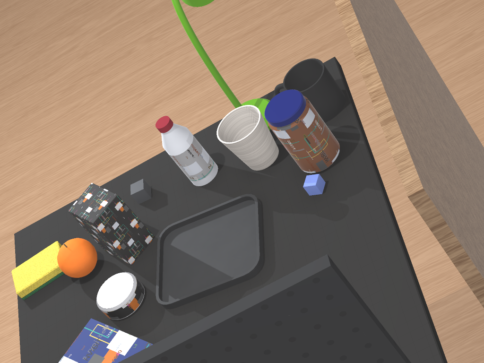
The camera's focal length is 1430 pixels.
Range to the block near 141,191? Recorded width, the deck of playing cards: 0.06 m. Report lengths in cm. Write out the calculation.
Actual span ≈ 3.9 cm
Edge pixels: (131, 195), (150, 186)
Apparent span = √((150 − 131)² + (195 − 186)²) = 21 px
Depth = focal length × actual span ÷ apparent span = 1430 × 3.9 ÷ 21 = 265.6 cm
